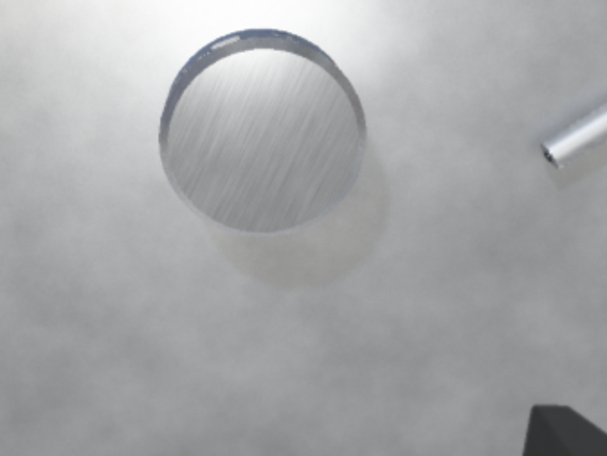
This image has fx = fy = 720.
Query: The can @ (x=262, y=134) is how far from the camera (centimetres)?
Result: 28.6 cm
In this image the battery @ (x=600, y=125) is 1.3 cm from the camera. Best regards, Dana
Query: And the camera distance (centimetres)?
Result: It looks closer to 32.3 cm, so I'd double-check that 1.3 cm.
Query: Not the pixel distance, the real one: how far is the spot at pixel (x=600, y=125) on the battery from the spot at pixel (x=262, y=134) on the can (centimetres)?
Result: 15.1 cm
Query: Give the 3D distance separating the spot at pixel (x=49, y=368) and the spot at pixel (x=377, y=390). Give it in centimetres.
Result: 16.8 cm
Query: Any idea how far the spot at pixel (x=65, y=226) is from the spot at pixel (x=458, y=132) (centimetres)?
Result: 18.6 cm
